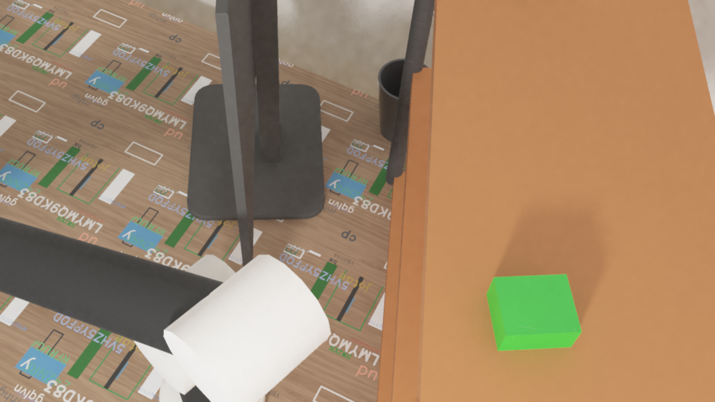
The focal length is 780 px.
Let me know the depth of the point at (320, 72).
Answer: The camera is separated from the point at (320, 72) by 1245 millimetres.
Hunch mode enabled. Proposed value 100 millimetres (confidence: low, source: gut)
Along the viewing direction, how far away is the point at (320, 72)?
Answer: The point at (320, 72) is at a depth of 1245 millimetres.
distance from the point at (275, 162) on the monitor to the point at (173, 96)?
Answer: Taking depth into account, the point at (275, 162) on the monitor and the point at (173, 96) are 186 millimetres apart.
